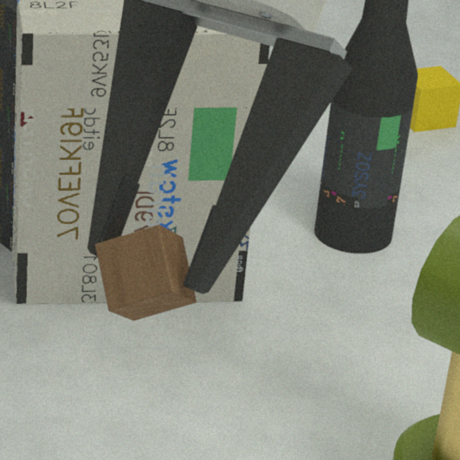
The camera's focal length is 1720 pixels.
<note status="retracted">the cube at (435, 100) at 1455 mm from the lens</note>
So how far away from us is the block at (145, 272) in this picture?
662 mm.

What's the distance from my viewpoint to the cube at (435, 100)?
1468 mm.

